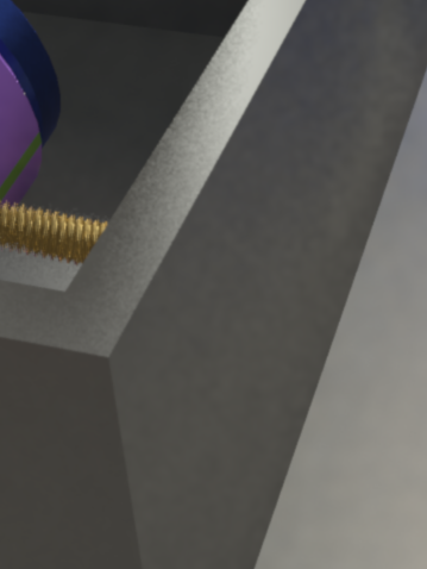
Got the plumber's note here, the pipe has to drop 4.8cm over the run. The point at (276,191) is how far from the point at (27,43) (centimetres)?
around 10.9cm
